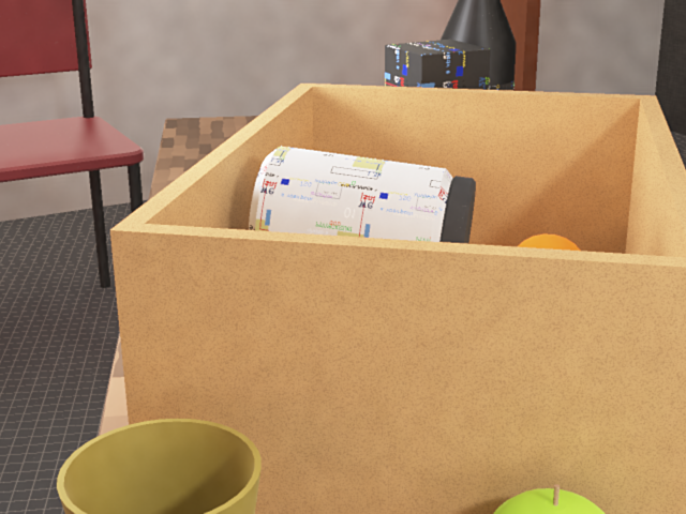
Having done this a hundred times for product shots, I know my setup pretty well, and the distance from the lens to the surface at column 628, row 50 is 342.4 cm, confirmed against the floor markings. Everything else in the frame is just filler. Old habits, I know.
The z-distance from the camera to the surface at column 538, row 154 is 68.9 cm.
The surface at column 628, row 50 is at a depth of 342.4 cm.
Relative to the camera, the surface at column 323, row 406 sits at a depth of 42.8 cm.
